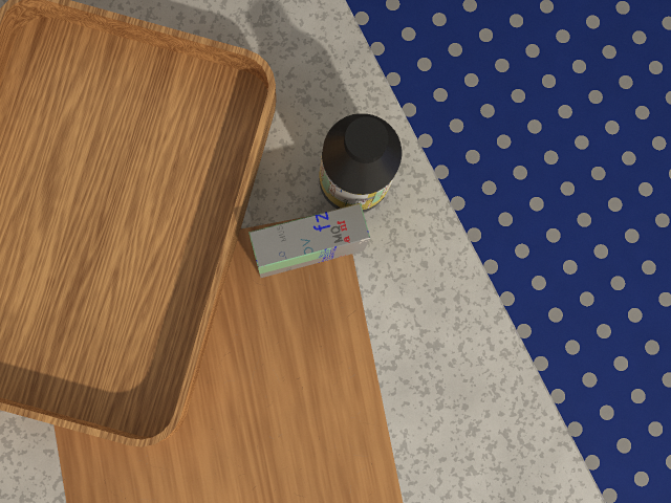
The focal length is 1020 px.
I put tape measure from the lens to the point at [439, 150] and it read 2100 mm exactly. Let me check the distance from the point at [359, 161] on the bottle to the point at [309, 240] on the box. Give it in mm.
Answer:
112 mm
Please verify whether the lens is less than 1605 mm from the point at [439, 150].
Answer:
no
